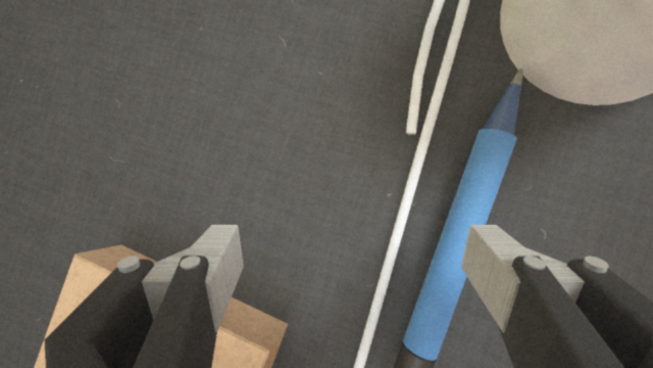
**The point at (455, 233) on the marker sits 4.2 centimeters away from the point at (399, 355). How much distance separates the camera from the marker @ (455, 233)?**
The camera is separated from the marker @ (455, 233) by 9.1 centimeters.

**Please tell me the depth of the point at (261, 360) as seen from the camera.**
The depth at the point at (261, 360) is 8.9 centimeters.

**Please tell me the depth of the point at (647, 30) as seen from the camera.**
The point at (647, 30) sits 6.1 centimeters from the camera.

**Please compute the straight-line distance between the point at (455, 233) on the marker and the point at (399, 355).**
The straight-line distance between the point at (455, 233) on the marker and the point at (399, 355) is 4.2 centimeters.

